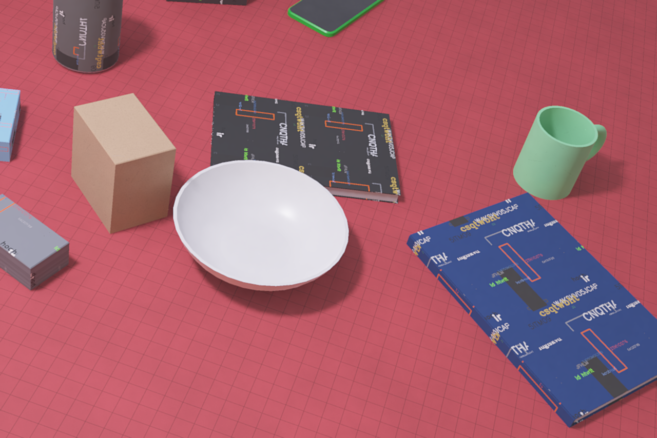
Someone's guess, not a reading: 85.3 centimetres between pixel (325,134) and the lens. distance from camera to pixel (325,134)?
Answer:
113 centimetres.
